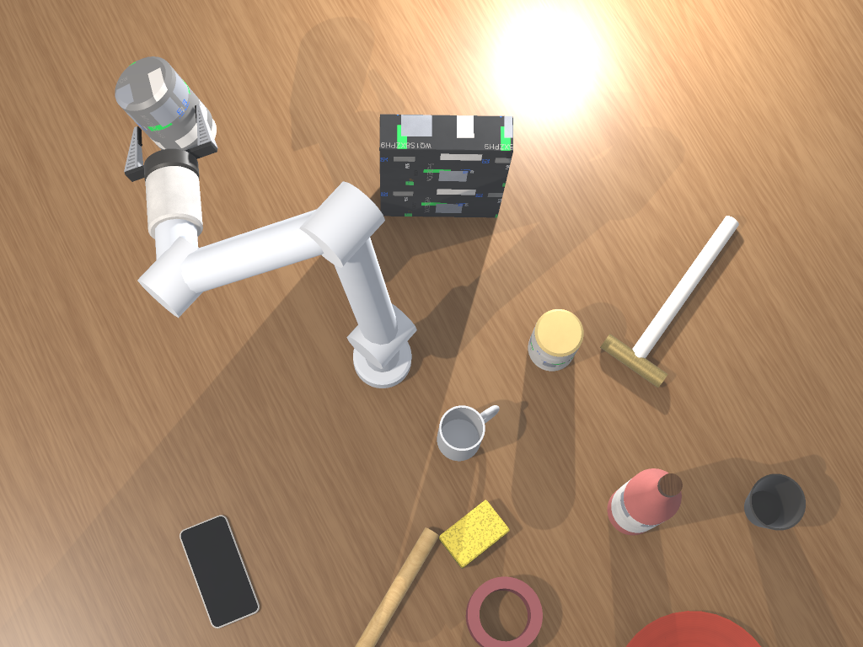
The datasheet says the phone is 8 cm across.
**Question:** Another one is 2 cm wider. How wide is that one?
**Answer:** Going by the figure you gave, it's 10 cm.

